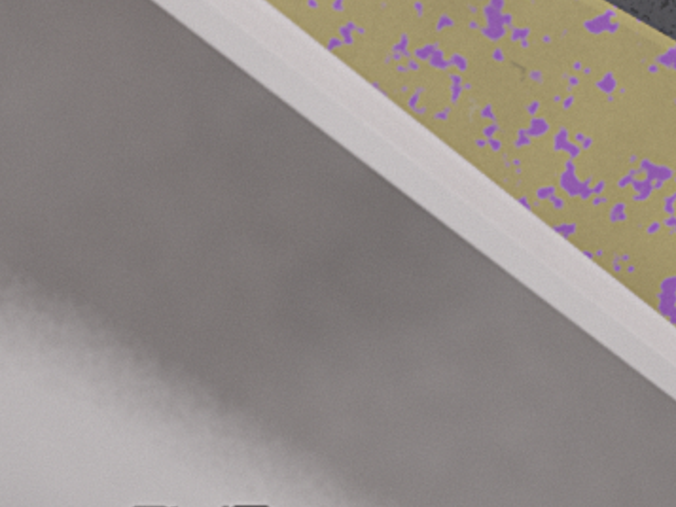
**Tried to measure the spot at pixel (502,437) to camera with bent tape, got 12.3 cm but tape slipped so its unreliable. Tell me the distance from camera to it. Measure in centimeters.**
The range from the camera to the spot at pixel (502,437) is 17.8 cm.

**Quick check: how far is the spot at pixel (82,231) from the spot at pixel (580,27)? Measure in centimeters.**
As the crow flies, the spot at pixel (82,231) to the spot at pixel (580,27) is 8.9 cm.

